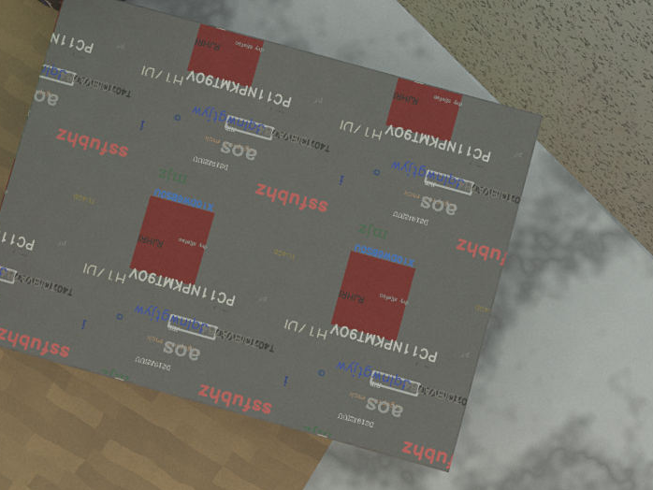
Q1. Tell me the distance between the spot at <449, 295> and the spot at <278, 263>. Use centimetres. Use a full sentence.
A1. Measured point to point, the spot at <449, 295> and the spot at <278, 263> are 7.4 centimeters apart.

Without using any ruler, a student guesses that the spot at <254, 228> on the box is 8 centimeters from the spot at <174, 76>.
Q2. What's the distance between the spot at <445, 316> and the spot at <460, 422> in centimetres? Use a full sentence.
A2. The vector from the spot at <445, 316> to the spot at <460, 422> has a length of 4.5 centimeters.

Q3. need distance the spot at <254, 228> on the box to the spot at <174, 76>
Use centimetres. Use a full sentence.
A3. From the spot at <254, 228> on the box to the spot at <174, 76> it is 7.5 centimeters.

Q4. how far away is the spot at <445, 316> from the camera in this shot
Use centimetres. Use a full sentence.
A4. The distance between the lens and the spot at <445, 316> is 50.2 centimeters.

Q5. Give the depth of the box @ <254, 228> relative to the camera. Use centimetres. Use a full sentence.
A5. The depth of the box @ <254, 228> is 50.4 centimeters.

